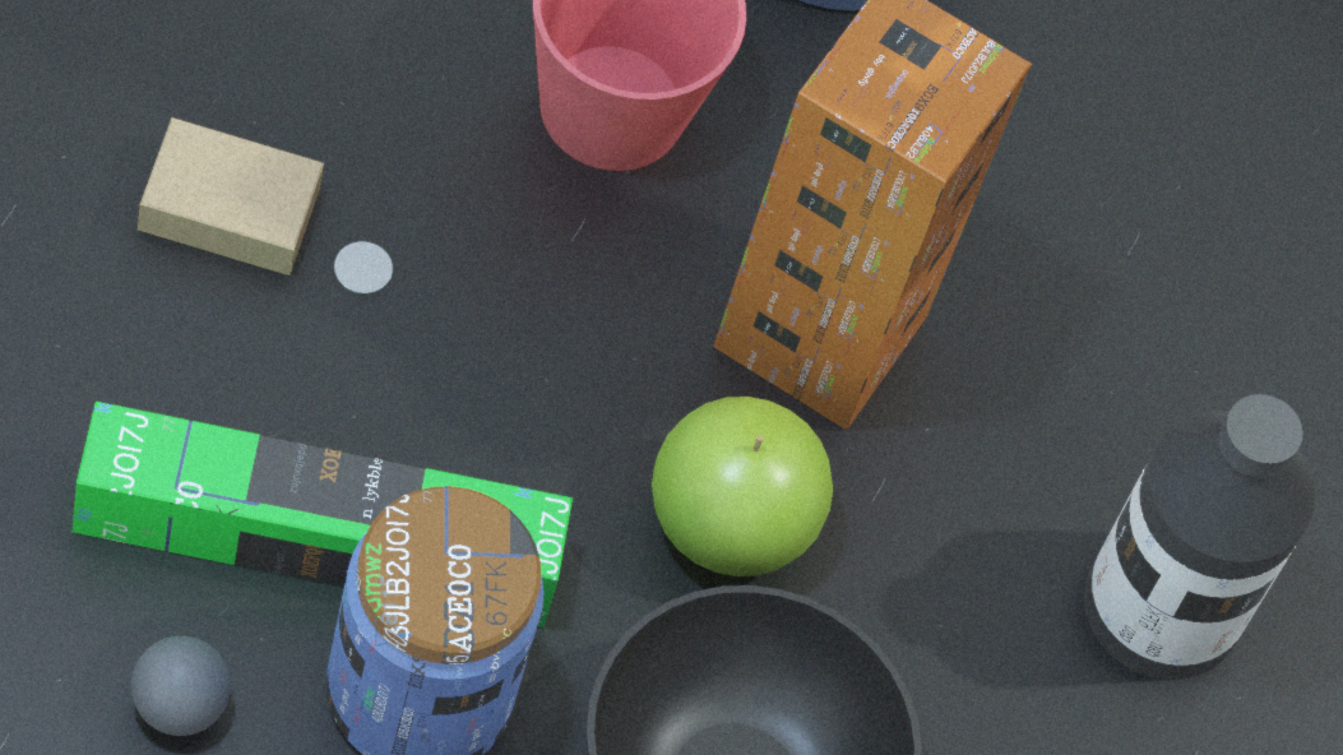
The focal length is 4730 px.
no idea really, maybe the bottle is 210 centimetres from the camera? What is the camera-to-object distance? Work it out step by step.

Physical size: about 6.6 cm
Edge pixels: (1132, 490), (1276, 576)
Size in pixels = sqrt((1276 - 1132)^2 + (576 - 490)^2) = 168 px
Distance from the camera = focal length * physical size / size in pixels = 4730 * 6.6 / 168 = 185.8 cm
